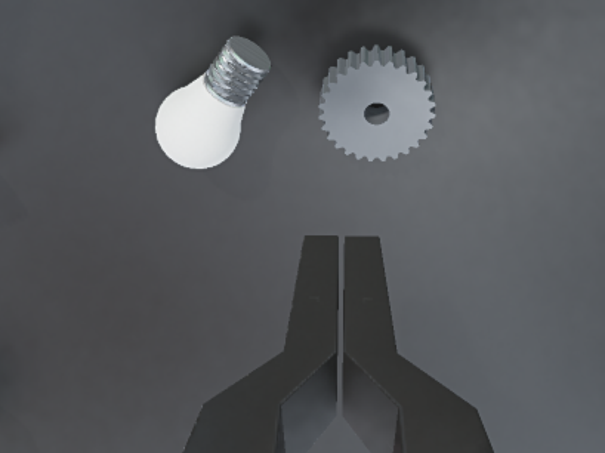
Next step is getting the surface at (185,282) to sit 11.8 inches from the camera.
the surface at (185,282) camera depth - 8.5 inches.
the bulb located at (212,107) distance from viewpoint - 6 inches.
